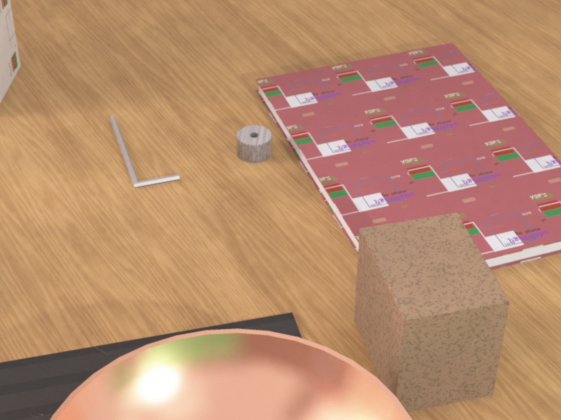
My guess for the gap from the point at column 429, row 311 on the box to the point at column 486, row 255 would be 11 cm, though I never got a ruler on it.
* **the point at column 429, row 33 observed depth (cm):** 93.2
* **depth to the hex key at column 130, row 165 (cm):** 78.6
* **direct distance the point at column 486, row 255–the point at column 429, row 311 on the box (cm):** 13.8
